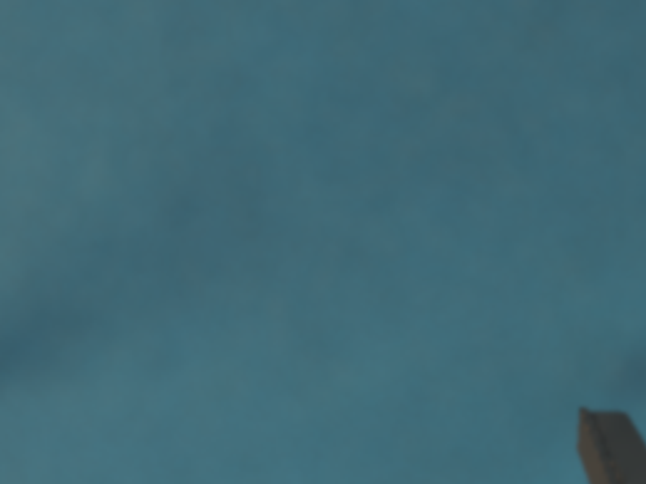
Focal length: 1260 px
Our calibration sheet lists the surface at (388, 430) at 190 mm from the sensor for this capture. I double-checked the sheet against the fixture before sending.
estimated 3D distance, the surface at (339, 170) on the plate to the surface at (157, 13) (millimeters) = 33
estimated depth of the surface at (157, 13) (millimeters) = 169
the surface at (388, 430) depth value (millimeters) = 190
